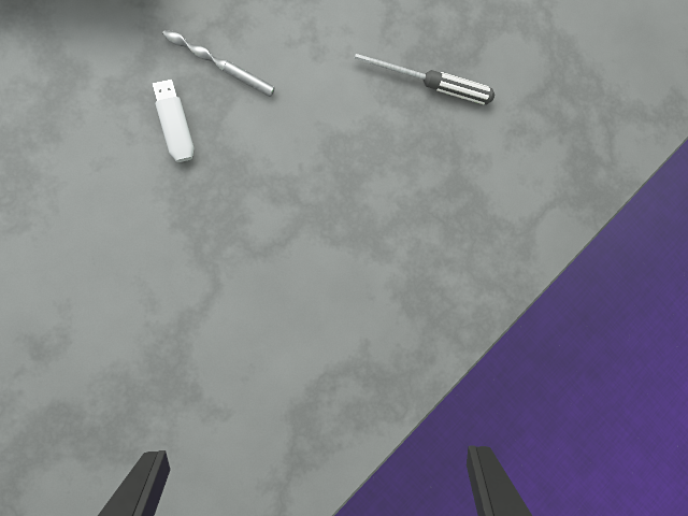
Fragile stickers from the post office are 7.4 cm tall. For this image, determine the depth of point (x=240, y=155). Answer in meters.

0.349m

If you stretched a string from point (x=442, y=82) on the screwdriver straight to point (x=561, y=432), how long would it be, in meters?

0.903m

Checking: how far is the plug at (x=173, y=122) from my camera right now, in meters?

0.333m

